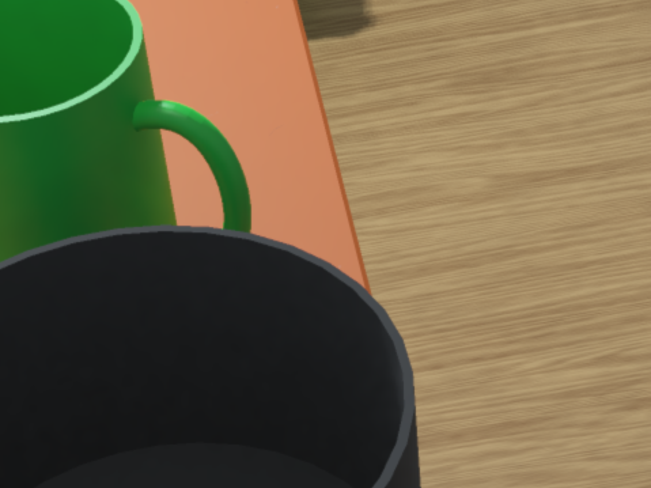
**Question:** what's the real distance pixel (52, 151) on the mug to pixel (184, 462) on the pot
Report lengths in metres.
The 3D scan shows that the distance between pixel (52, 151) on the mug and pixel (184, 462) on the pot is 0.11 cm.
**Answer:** About 0.114 m, going by the photo. Is 0.11 cm a typo?

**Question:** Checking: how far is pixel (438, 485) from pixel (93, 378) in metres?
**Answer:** ~1.287 m

